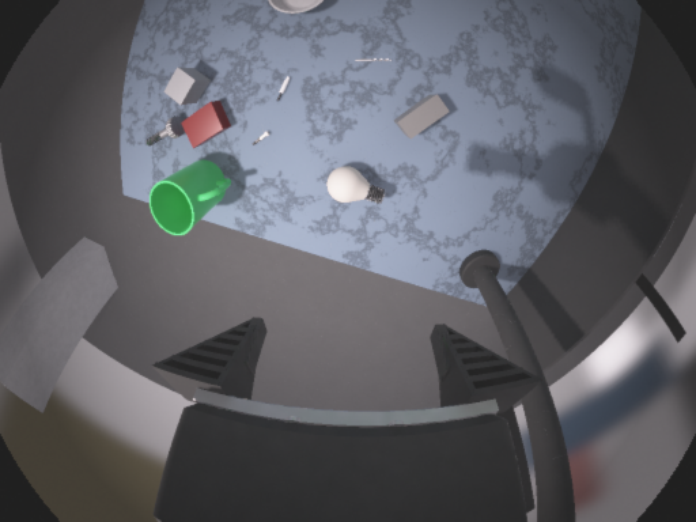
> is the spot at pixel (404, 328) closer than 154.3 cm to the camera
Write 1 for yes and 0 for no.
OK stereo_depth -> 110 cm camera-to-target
1
